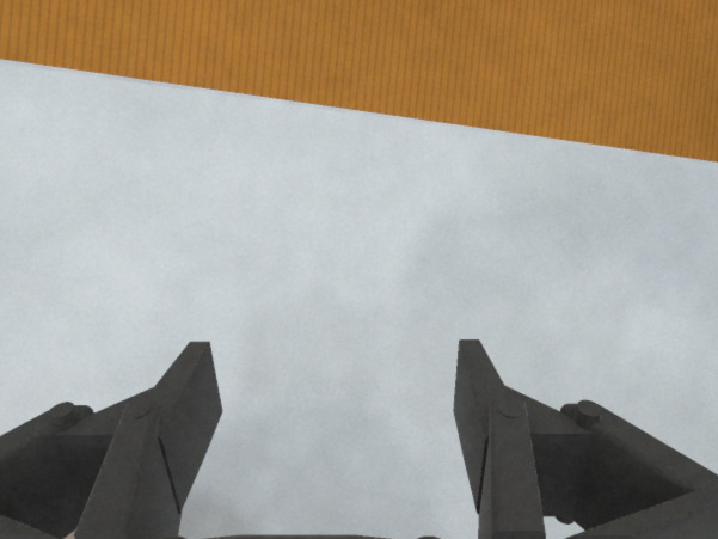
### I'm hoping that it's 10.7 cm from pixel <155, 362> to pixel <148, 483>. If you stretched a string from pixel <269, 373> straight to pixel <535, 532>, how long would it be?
Close to 13 cm.

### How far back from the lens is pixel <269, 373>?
18.5 cm.

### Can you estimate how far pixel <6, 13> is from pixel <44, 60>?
Roughly 10.9 cm in a straight line.

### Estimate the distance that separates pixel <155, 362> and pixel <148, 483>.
roughly 10.2 cm

